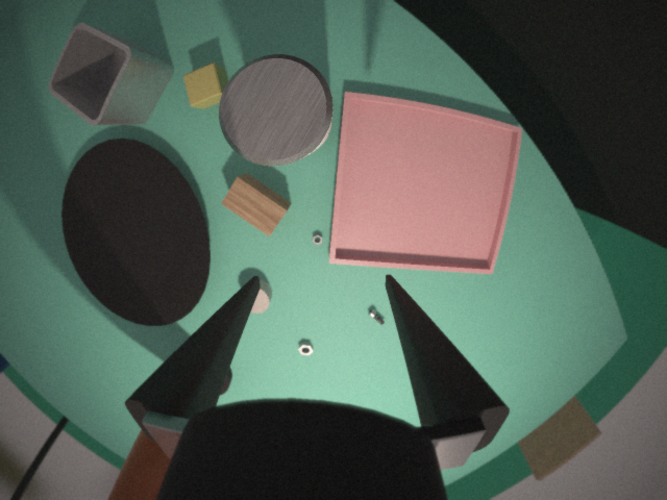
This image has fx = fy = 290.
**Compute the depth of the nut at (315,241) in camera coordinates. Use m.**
0.307 m

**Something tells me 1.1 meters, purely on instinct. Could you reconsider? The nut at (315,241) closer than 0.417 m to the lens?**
yep

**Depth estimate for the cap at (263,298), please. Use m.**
0.312 m

